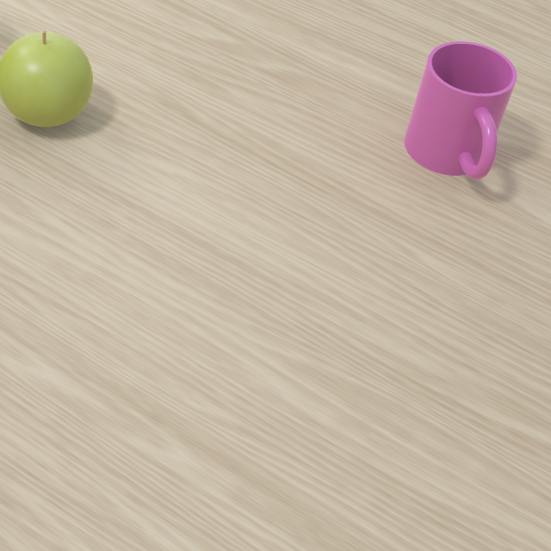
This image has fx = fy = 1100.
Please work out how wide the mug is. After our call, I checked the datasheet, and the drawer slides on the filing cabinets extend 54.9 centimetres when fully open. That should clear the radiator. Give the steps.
Distance: about 81.5 cm
Edges: (416, 96), (501, 120)
Size in pixels = sqrt((501 - 416)^2 + (120 - 96)^2) = 88 px
Actual size = distance * size in pixels / focal length = 81.5 * 88 / 1100 = 6.5 cm
